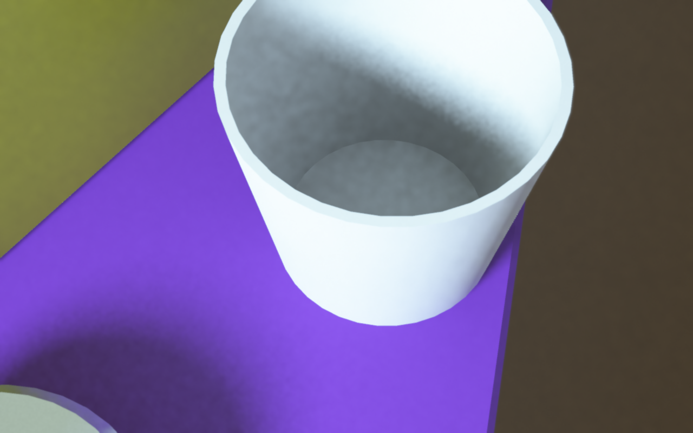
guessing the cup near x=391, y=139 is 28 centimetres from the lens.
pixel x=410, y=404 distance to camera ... 45.5 centimetres
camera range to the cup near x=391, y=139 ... 49.6 centimetres
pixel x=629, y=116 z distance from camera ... 162.7 centimetres
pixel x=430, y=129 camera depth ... 48.9 centimetres
